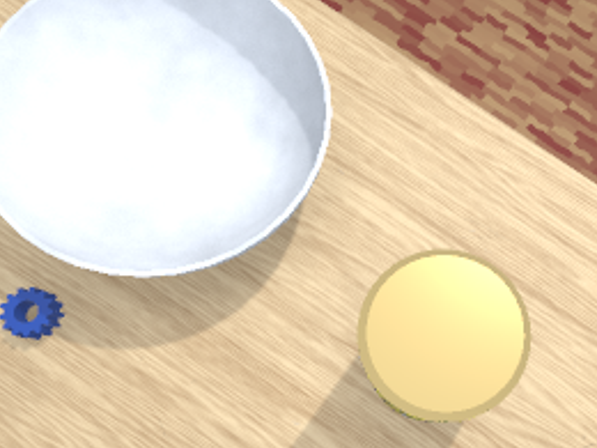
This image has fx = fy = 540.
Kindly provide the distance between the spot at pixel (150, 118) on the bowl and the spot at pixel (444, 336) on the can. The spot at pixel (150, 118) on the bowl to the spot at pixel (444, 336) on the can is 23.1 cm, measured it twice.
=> 23.1 cm
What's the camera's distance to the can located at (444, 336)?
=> 19.1 cm
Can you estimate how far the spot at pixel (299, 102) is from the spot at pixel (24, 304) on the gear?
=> 17.9 cm
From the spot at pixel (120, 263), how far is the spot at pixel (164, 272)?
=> 3.3 cm
